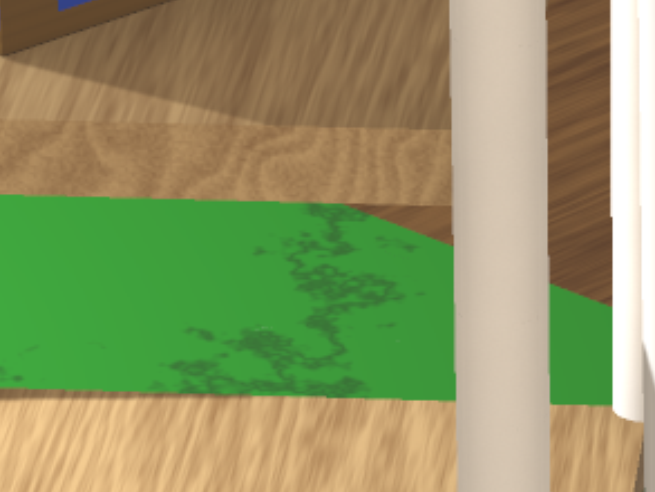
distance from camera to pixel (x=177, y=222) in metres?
2.07 metres
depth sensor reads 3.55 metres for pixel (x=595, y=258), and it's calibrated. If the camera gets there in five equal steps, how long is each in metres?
0.71 metres
